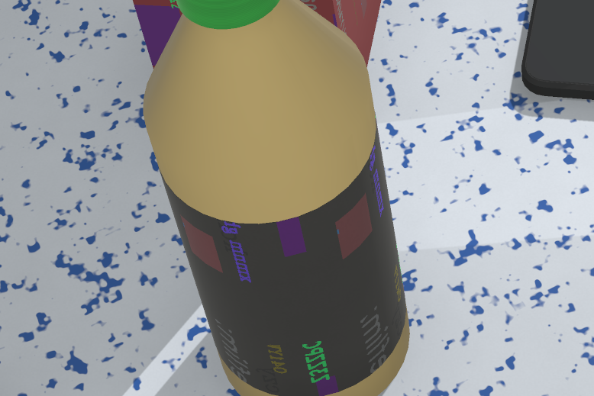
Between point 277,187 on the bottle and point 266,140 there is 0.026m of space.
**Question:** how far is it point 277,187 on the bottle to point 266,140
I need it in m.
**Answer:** 0.026m

